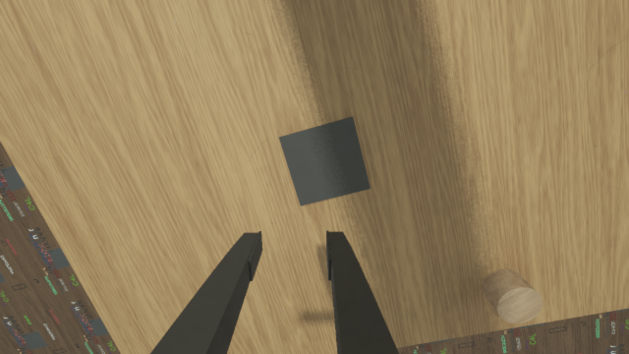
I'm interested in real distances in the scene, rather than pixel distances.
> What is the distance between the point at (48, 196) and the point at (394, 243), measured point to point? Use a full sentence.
The direct distance between the point at (48, 196) and the point at (394, 243) works out to 31.5 centimeters.
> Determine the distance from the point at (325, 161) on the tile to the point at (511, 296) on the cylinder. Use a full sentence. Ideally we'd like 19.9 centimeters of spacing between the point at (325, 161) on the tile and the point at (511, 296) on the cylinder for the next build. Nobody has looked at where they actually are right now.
The segment joining the point at (325, 161) on the tile and the point at (511, 296) on the cylinder has a length of 18.7 centimeters.
